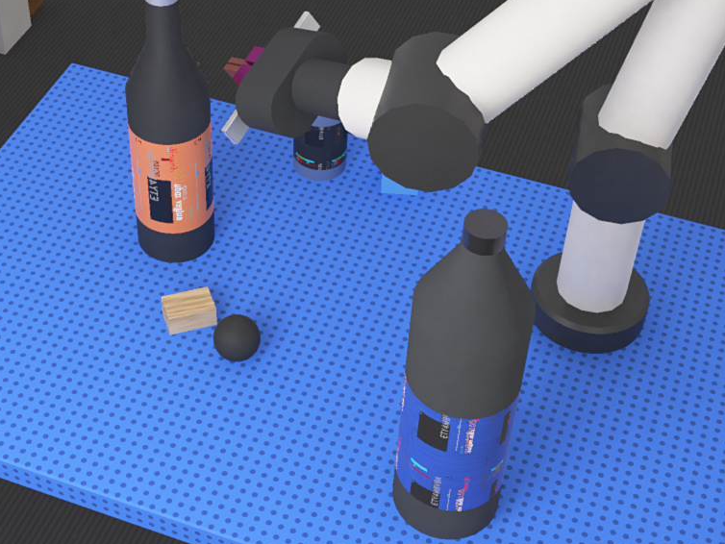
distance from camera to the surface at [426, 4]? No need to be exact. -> 324 cm.
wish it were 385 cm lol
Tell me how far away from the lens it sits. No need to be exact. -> 324 cm.
